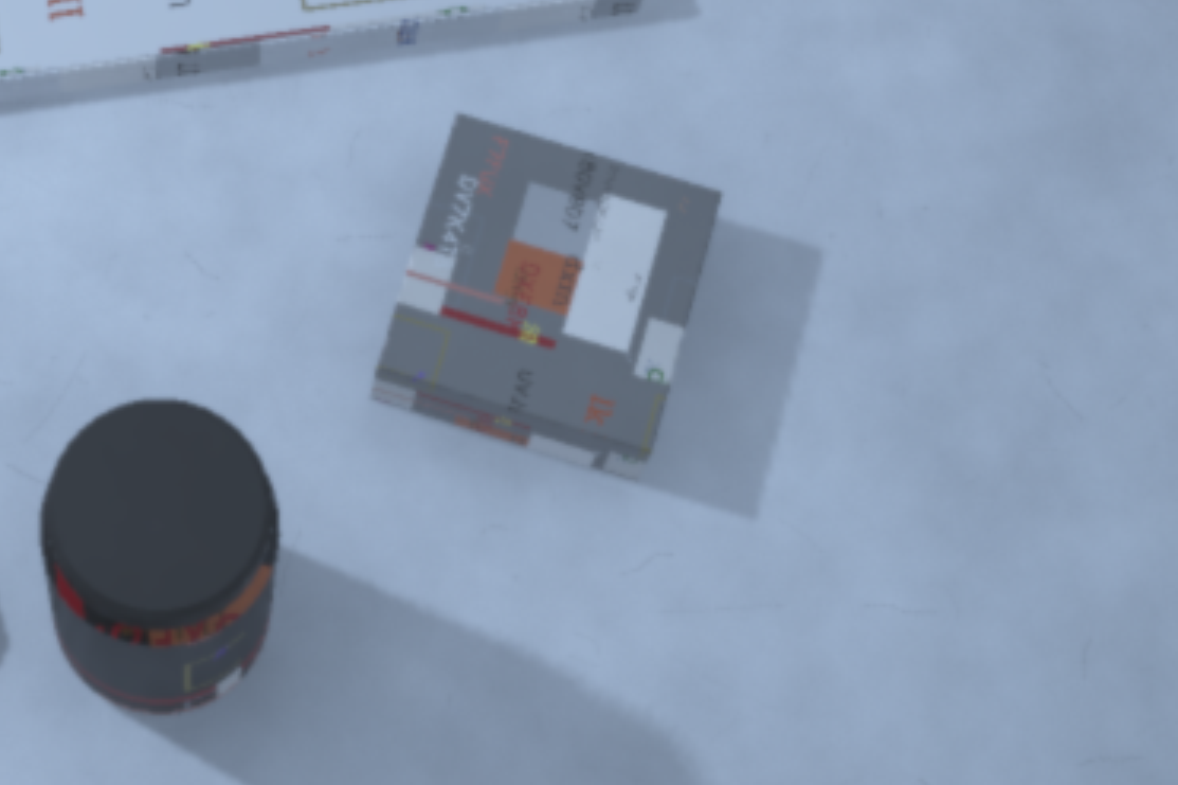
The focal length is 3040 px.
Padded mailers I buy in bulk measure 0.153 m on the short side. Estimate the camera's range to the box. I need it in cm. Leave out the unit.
85.1

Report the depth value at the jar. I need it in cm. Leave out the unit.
73.5

